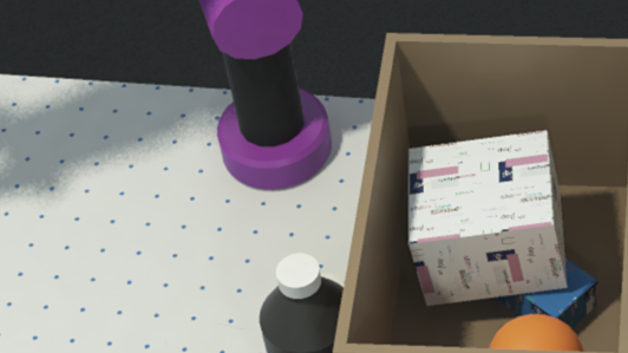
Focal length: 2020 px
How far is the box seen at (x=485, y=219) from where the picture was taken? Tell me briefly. Relative to the camera, the box seen at (x=485, y=219) sits at a depth of 1.5 m.
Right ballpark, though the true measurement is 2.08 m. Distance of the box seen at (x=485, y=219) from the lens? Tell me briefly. The box seen at (x=485, y=219) has a depth from the camera of 2.08 m.
